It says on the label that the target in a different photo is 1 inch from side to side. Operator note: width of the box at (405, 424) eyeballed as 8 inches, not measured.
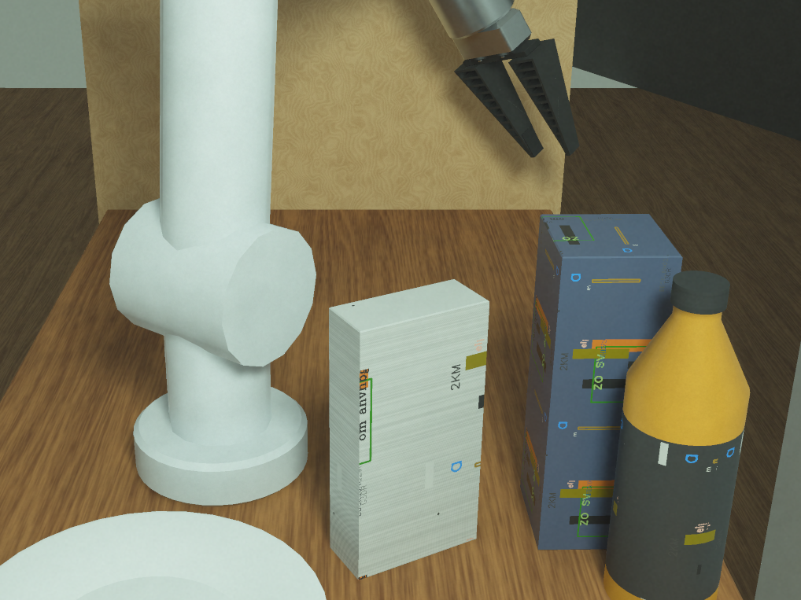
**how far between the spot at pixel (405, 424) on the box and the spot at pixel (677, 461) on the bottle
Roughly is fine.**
Approx. 6 inches

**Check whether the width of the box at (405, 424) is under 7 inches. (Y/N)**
Y

